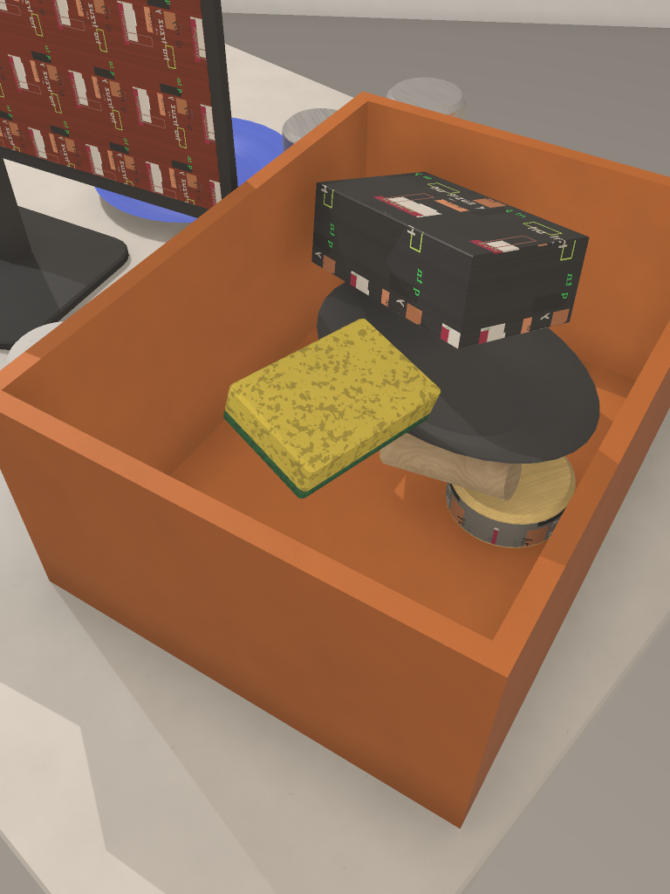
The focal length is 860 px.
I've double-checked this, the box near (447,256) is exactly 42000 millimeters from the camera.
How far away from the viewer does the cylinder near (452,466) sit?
552 millimeters
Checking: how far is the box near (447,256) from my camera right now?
About 521 millimeters, going by the photo. Is 42000 millimeters a typo?
